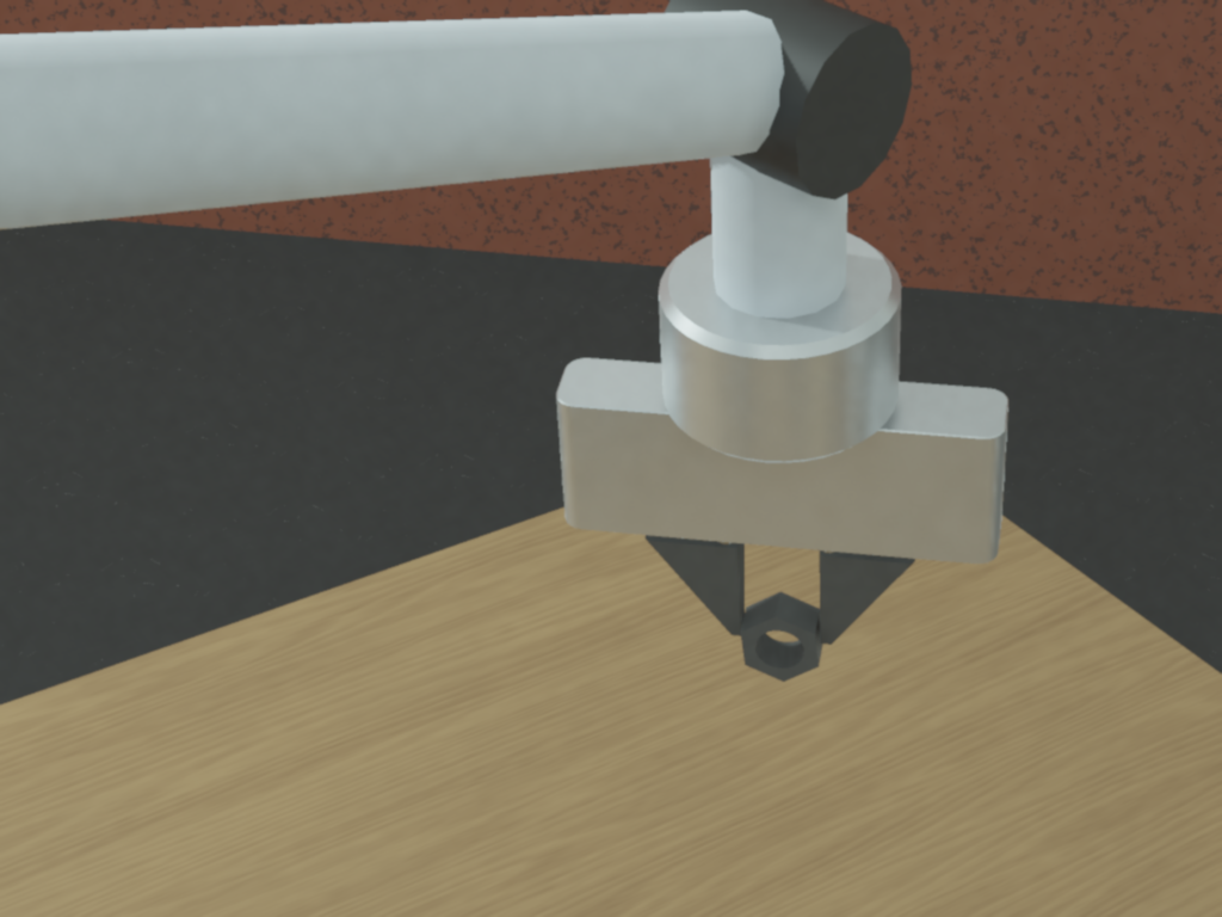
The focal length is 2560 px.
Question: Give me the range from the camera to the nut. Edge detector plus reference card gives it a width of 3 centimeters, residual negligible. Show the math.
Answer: Actual size: about 3.0 cm, as given
Opposite edges: (741, 640), (819, 632)
Size in the image = sqrt((819 - 741)^2 + (640 - 632)^2) = 78 px
Depth = focal length * actual size / size in the image = 2560 * 3.0 / 78 = 98.5 cm
